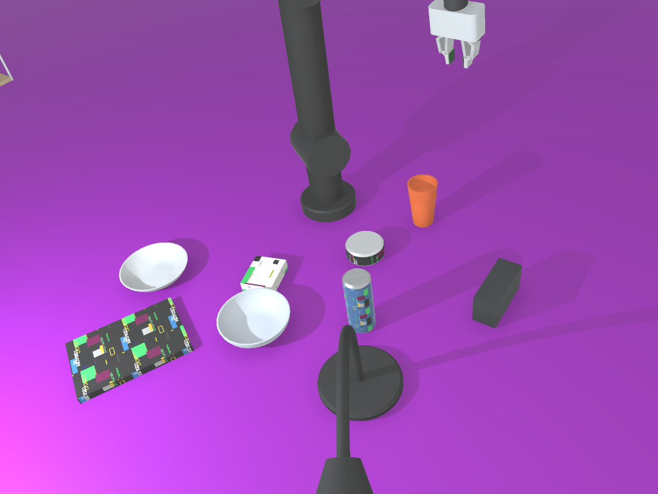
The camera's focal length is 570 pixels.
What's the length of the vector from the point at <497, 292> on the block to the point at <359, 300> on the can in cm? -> Roughly 25.9 centimeters
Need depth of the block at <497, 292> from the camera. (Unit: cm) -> Roughly 107.2 centimeters
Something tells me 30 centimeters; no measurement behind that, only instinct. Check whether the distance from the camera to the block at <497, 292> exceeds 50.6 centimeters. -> Yes
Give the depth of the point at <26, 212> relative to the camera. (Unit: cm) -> Roughly 157.8 centimeters
